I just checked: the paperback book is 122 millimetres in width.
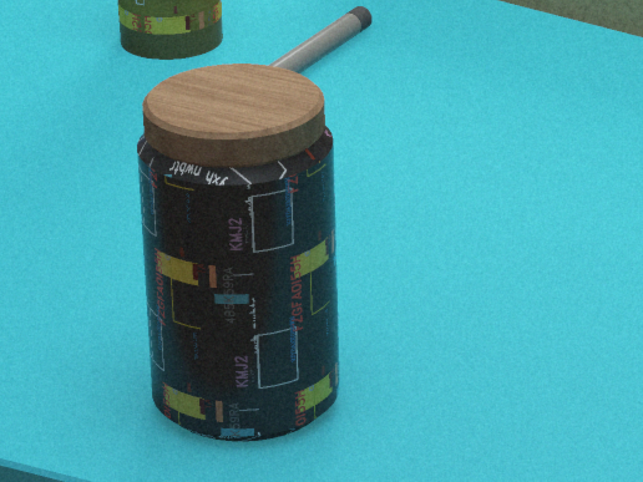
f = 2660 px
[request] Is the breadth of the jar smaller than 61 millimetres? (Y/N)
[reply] N
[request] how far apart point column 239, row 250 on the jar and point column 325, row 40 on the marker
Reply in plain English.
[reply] Straight line: 416 millimetres.
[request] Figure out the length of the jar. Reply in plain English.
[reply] Probably 153 millimetres.
